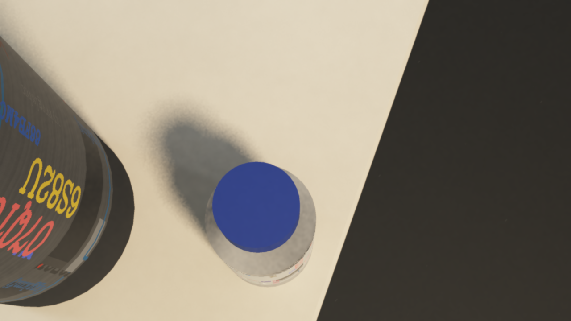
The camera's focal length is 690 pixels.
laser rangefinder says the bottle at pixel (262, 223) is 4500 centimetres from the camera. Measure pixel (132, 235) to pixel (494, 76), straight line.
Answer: 98.9 centimetres
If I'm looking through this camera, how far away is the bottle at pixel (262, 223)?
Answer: Roughly 23.3 centimetres. The 4500 centimetres figure must have the wrong number or unit.
